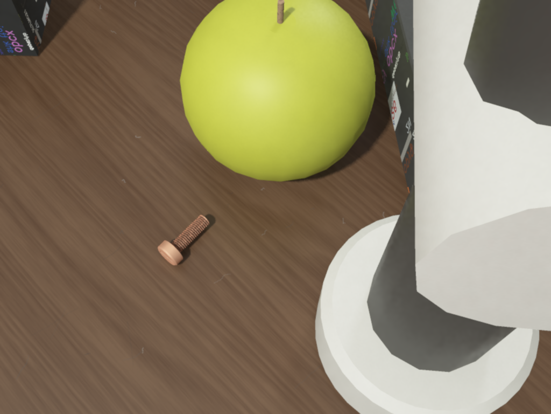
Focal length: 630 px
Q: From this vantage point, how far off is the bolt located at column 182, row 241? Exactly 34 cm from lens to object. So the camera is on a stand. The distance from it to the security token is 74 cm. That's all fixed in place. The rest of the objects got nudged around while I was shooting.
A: 34 cm
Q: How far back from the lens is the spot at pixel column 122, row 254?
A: 34.6 cm
